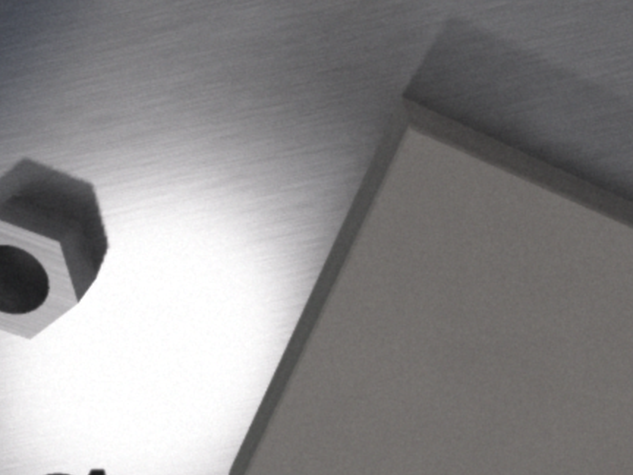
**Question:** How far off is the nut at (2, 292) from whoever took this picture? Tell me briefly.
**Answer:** Depth: 220 mm.

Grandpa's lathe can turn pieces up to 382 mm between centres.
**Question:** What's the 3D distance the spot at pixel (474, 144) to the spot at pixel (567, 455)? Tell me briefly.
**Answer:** approx 93 mm

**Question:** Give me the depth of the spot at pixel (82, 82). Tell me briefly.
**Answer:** The depth is 205 mm.

